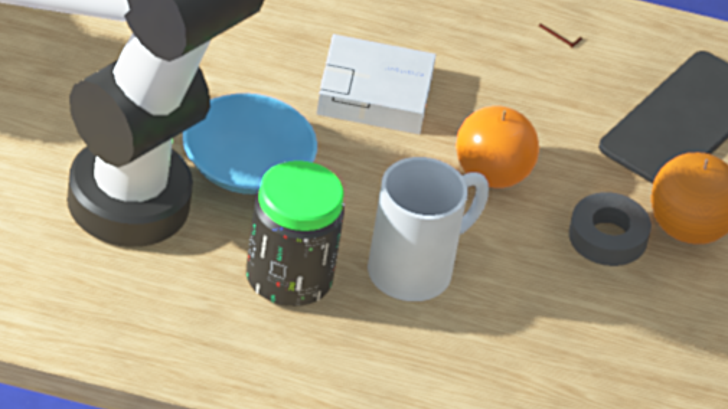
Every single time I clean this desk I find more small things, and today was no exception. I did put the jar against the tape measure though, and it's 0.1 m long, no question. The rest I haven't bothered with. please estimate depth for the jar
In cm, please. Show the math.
Actual span = 10.0 cm (as stated)
Edge pixels: (284, 304), (307, 161)
Span in pixels = √((307 - 284)² + (304 - 161)²) = 145 px
Focal length ≈ 4840 px
Depth = focal length × actual span / span in pixels = 4840 × 10.0 / 145 = 333.8 cm
